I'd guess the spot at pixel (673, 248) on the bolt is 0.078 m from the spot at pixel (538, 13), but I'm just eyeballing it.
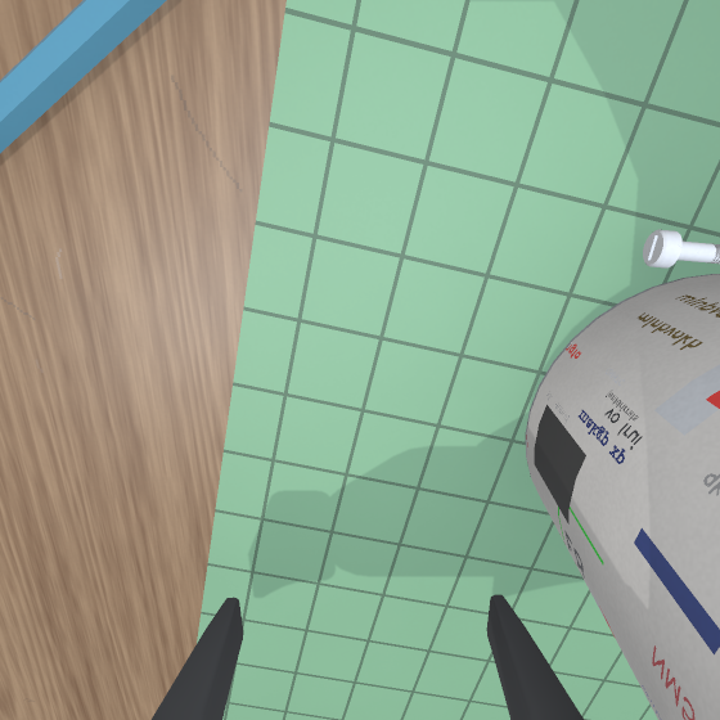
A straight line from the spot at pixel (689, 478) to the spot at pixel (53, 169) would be 0.127 m long.
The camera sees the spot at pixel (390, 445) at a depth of 0.124 m.
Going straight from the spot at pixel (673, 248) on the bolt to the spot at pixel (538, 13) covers 0.052 m.
